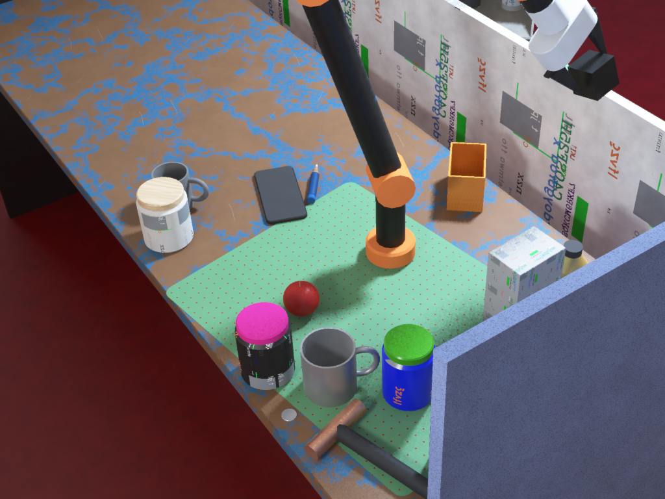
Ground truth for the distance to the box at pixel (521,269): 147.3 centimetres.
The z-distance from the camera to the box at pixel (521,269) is 147.3 centimetres.
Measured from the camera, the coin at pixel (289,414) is 147.9 centimetres away.
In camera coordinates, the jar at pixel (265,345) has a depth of 145.2 centimetres.
